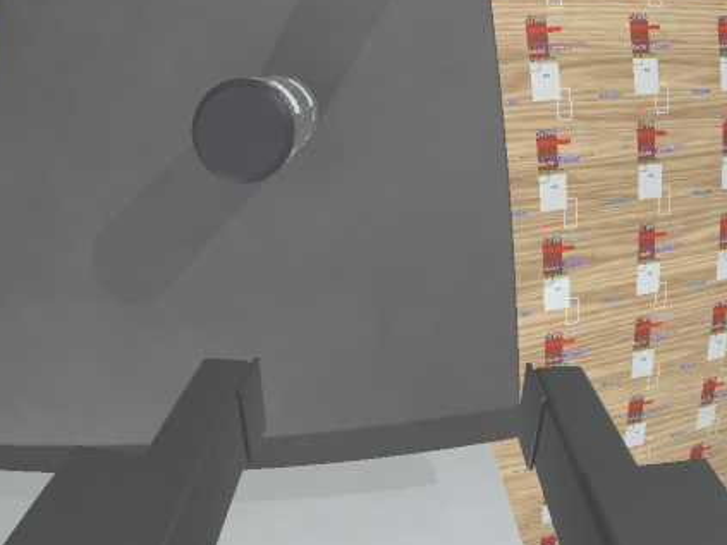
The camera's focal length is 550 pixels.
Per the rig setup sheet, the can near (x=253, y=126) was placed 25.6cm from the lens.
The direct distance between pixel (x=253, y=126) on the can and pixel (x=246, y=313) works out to 21.3cm.
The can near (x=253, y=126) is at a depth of 25.6cm.
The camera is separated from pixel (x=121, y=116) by 38.3cm.
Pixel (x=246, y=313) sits 43.8cm from the camera.
